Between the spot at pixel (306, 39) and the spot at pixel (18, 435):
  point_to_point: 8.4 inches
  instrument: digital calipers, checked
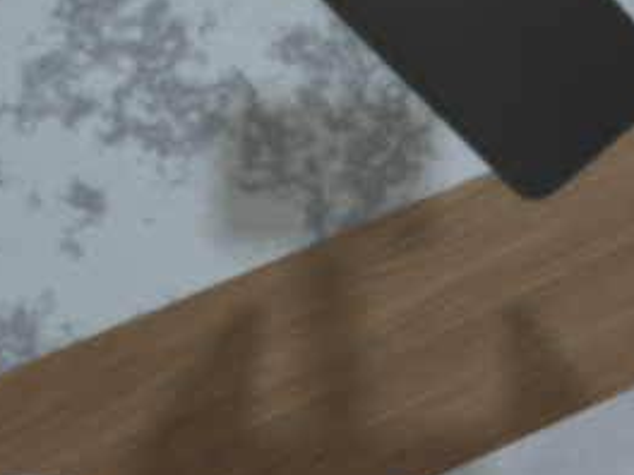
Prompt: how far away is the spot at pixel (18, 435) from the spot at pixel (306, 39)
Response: 8.4 inches

